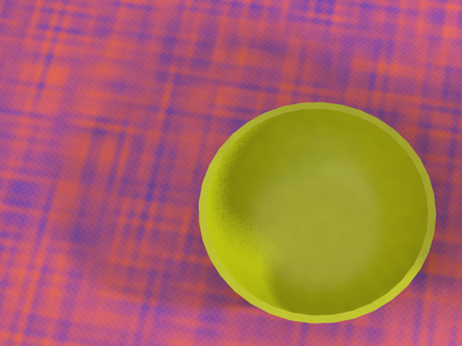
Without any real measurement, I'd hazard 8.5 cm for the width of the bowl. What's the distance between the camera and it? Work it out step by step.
True size ≈ 9.3 cm
Opposite edges: (199, 212), (435, 212)
Apparent size = 435 - 199 = 236 px
Focal length ≈ 970 px
Distance = focal length × true size / apparent size = 970 × 9.3 / 236 = 38.2 cm
